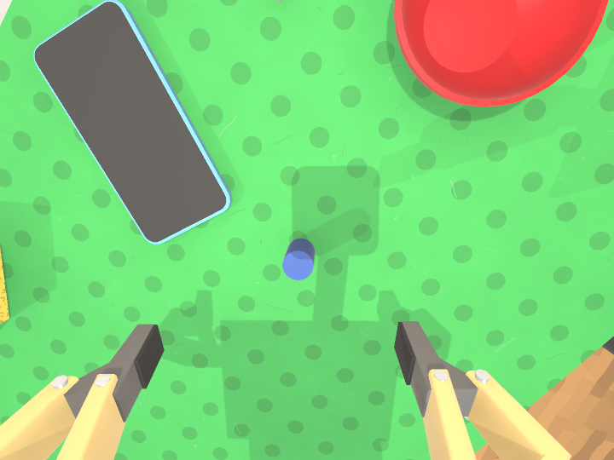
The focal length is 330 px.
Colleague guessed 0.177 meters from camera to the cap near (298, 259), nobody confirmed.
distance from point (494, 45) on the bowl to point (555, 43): 0.03 meters
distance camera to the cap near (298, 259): 0.203 meters
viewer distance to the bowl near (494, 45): 0.193 meters
